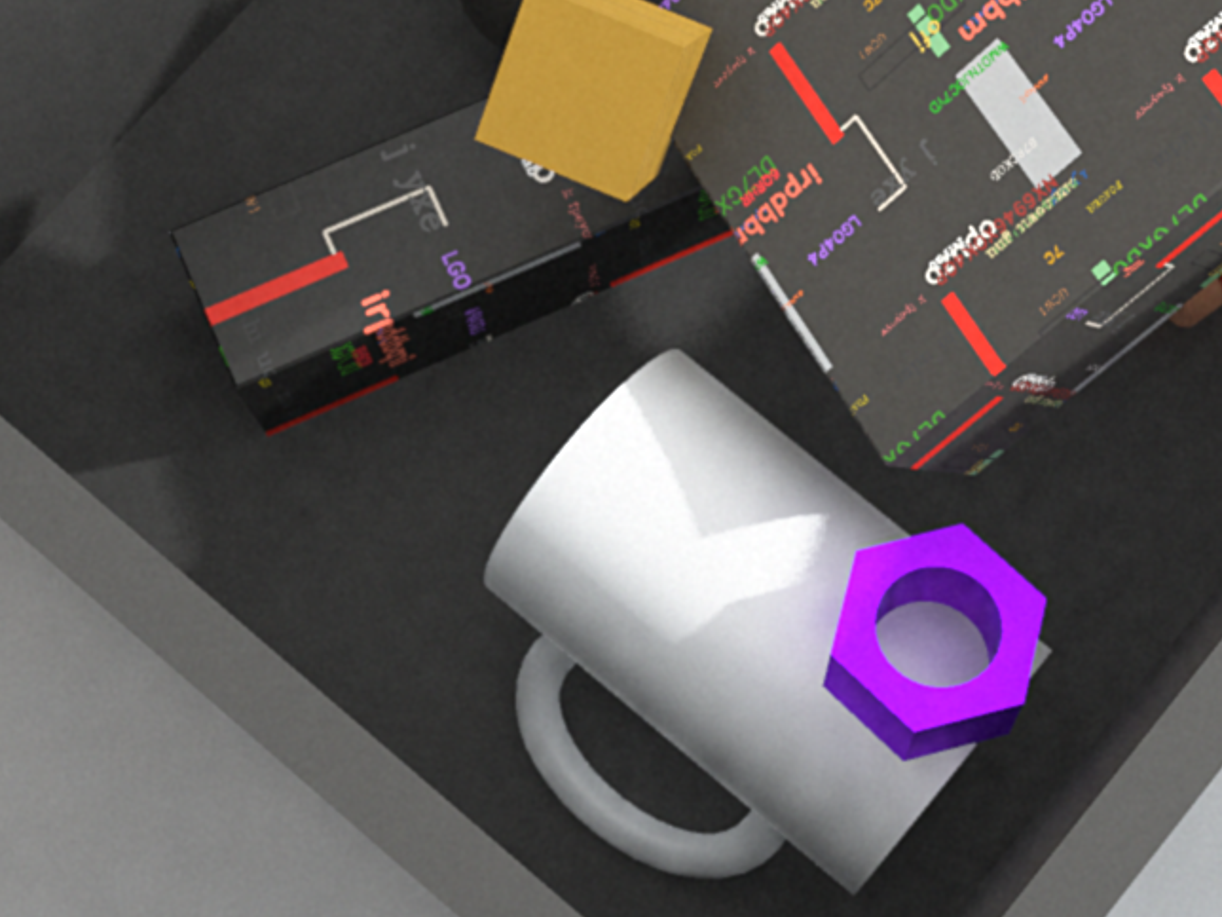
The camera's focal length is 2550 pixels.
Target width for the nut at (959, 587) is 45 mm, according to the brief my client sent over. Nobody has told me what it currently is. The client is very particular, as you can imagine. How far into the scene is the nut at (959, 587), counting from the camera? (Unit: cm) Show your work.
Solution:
Real size ≈ 3.9 cm
Edge pixels: (838, 619), (1032, 667)
Size in the image = √((1032 − 838)² + (667 − 619)²) = 200 px
Depth = focal length × real size ÷ size in the image = 2550 × 3.9 ÷ 200 = 49.7 cm
